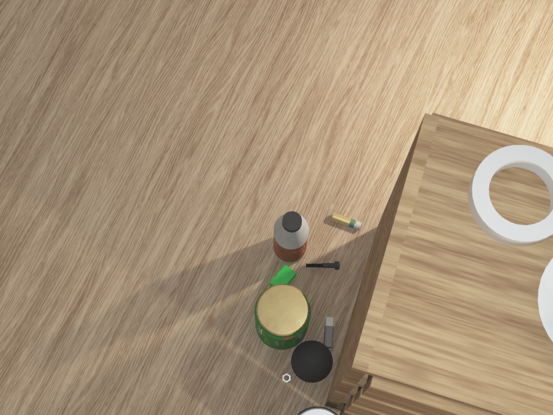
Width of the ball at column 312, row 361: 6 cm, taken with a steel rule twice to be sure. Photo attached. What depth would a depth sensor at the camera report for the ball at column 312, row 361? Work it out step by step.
Physical size = 6.0 cm, as given
Endpoints: (291, 361), (332, 361)
Apparent size = 332 - 291 = 41 px
Focal length ≈ 980 px
Distance from the camera = focal length × physical size / apparent size = 980 × 6.0 / 41 = 143.4 cm
